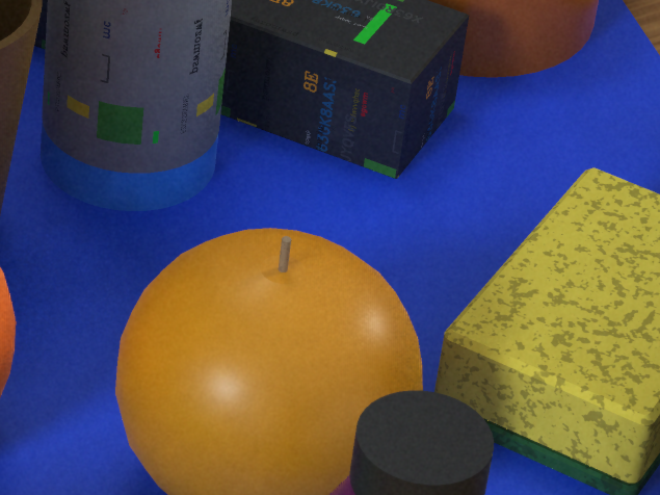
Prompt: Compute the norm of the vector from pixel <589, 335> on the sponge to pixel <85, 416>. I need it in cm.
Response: 14.5 centimeters.

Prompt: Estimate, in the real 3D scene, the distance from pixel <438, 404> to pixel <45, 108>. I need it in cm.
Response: 28.6 centimeters.

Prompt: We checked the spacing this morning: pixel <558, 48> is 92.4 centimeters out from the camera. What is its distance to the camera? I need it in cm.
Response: 92.4 centimeters.

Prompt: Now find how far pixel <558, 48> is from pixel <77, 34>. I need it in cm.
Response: 19.5 centimeters.

